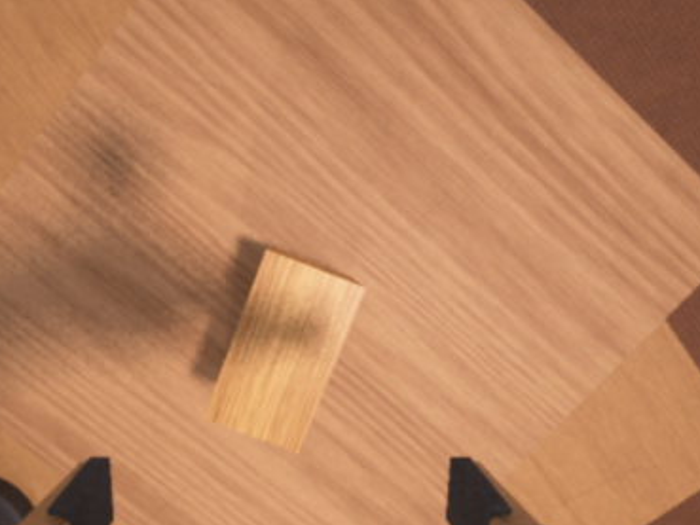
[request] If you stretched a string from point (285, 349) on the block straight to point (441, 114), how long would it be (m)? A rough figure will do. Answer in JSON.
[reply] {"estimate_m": 0.18}
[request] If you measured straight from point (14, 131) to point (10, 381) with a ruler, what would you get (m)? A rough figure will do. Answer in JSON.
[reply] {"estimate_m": 0.17}
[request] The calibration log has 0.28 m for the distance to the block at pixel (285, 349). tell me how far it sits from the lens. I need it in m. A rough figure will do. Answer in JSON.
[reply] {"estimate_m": 0.28}
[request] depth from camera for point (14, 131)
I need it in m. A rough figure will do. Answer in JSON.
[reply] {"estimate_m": 0.33}
